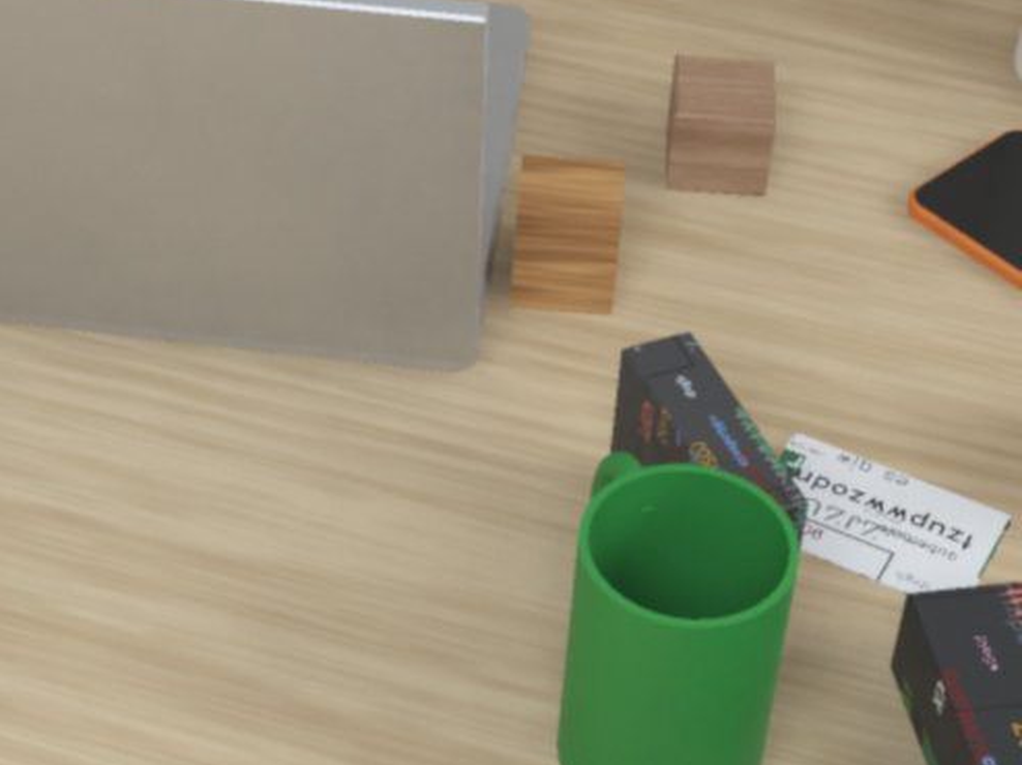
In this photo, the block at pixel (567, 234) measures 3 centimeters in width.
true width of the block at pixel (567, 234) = 3 centimeters
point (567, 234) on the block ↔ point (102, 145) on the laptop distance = 14 centimeters
